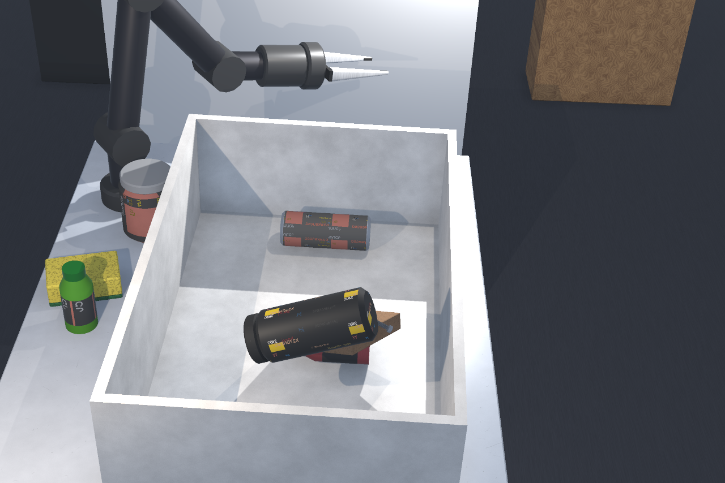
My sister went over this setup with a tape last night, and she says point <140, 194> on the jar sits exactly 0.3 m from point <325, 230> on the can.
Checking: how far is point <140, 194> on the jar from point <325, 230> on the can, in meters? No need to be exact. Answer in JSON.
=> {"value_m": 0.3}
